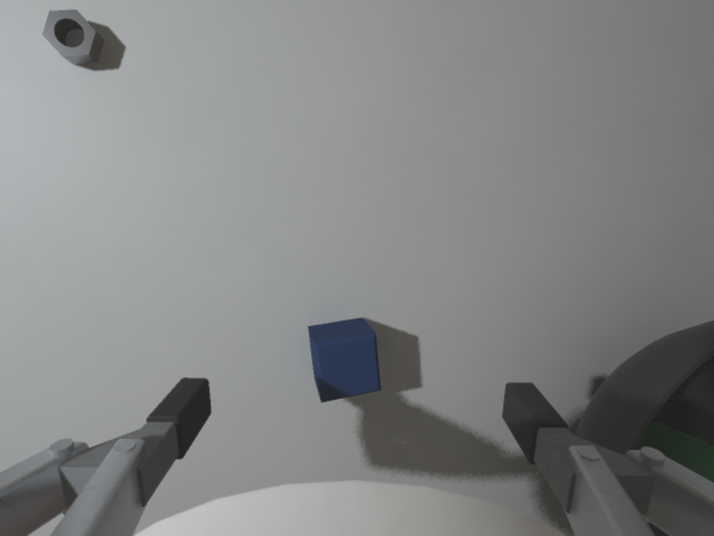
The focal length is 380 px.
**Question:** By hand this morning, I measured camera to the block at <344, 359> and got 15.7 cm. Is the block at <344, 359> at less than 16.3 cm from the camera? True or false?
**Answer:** true

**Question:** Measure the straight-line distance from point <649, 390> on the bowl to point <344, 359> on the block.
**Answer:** 13.3 cm

